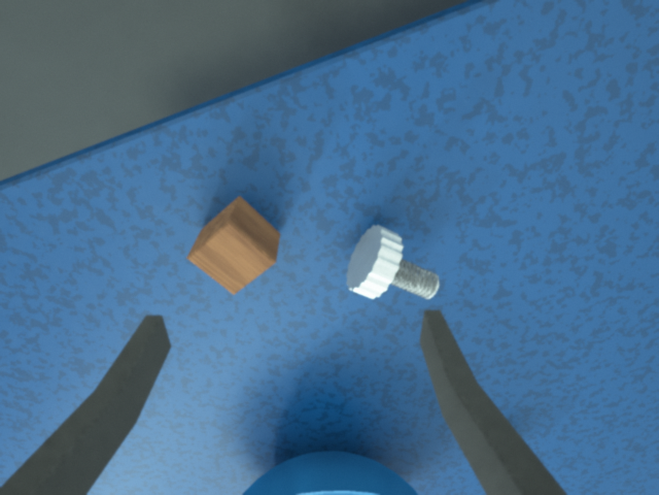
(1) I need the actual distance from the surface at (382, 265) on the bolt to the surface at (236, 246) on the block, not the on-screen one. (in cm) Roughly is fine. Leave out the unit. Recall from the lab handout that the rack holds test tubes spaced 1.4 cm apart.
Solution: 7
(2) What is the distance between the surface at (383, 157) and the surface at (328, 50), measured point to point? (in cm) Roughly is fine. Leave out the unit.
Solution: 64
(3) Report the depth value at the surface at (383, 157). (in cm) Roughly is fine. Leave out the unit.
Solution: 20
